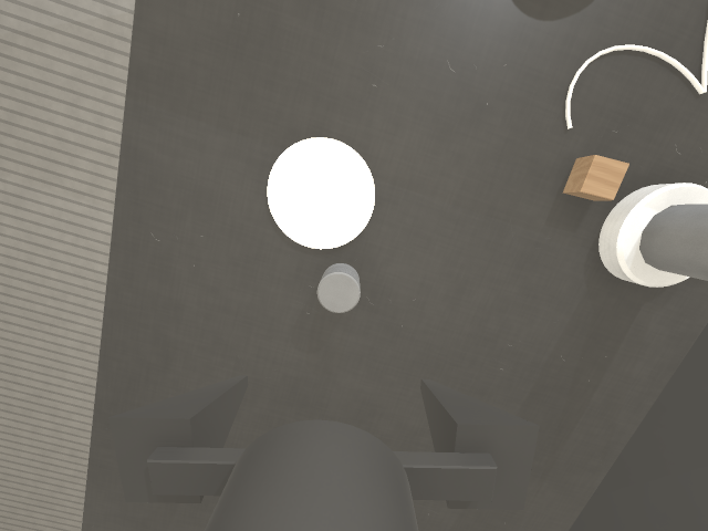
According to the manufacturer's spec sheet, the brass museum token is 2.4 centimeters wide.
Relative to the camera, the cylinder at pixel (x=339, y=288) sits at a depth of 22 centimeters.
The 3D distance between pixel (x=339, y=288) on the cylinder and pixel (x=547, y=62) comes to 25 centimeters.
